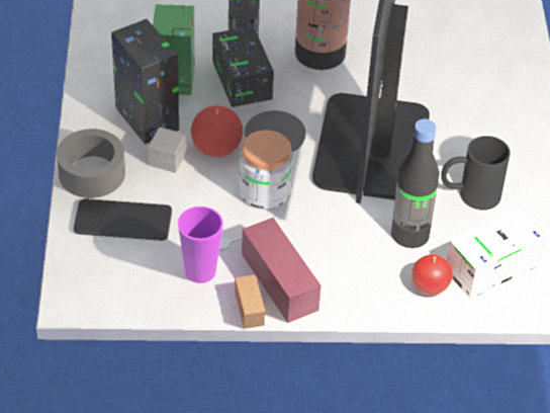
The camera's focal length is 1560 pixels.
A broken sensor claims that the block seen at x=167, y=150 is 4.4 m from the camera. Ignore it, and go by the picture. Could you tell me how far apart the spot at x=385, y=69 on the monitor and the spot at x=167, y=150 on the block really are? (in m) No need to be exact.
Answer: Around 0.4 m, point to point.
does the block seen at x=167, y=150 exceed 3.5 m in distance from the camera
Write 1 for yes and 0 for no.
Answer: 0
